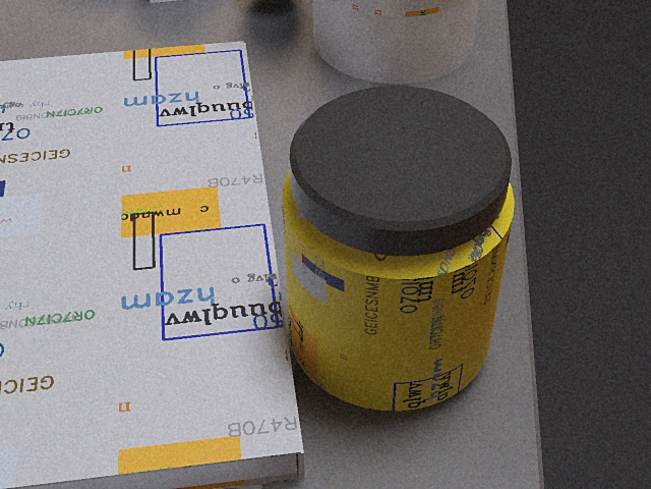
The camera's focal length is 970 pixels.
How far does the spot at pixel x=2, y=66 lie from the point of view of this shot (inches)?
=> 19.2
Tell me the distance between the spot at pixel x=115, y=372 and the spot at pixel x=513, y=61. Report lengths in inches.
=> 58.5
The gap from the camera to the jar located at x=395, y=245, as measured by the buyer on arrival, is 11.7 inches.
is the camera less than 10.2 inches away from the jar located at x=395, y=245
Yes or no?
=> no
